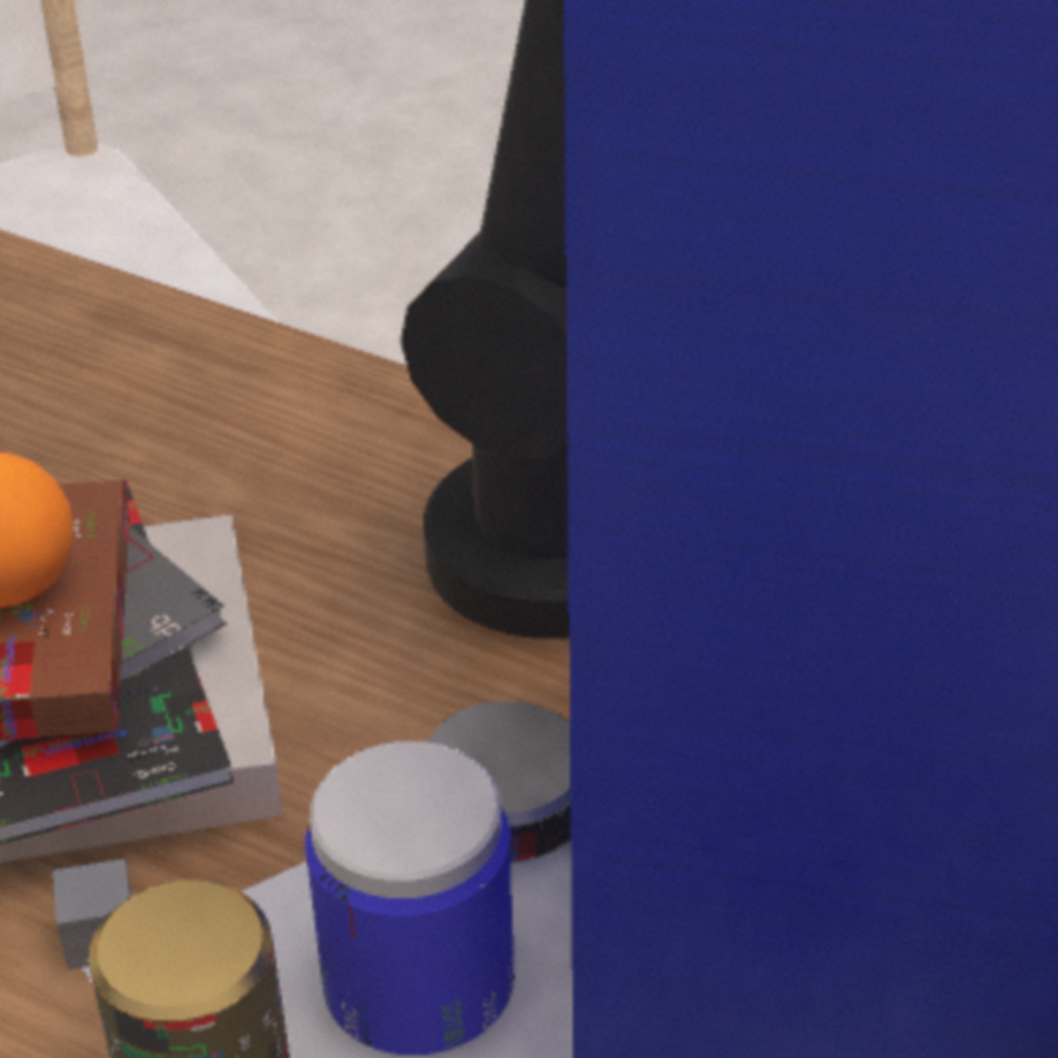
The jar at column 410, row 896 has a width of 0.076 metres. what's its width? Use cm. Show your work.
Physical size = 7.6 cm (your figure)
Answer: 7.6 cm
